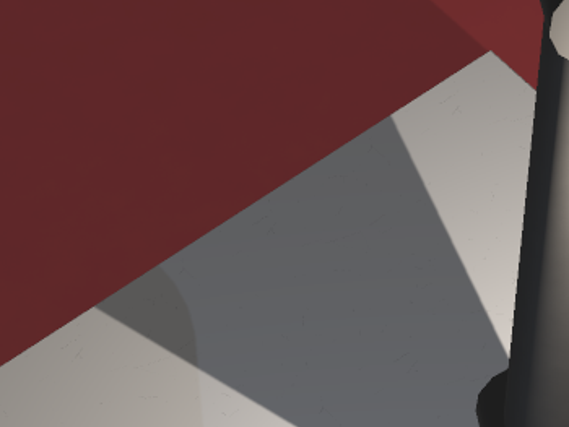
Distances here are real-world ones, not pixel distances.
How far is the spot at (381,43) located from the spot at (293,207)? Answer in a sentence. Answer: Measured in 3D, the distance from the spot at (381,43) to the spot at (293,207) is 1.16 m.
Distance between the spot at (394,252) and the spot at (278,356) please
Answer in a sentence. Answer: A straight line from the spot at (394,252) to the spot at (278,356) would be 0.14 m long.
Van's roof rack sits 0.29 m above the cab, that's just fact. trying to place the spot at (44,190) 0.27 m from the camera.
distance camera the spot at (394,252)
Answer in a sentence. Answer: The distance between the lens and the spot at (394,252) is 3.78 m.
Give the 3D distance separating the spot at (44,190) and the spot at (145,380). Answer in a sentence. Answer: In the real scene, the spot at (44,190) and the spot at (145,380) are separated by 1.19 m, point to point.
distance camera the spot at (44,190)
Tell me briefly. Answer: The scene depth at the spot at (44,190) is 4.89 m.
